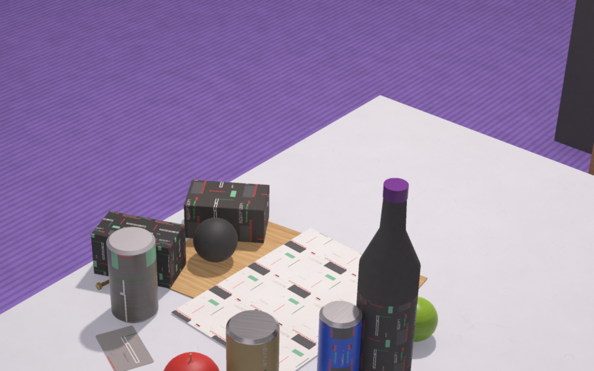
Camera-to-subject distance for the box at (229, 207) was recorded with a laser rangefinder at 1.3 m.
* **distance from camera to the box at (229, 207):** 1.3 m
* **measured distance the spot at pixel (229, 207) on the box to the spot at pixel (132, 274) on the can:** 0.18 m
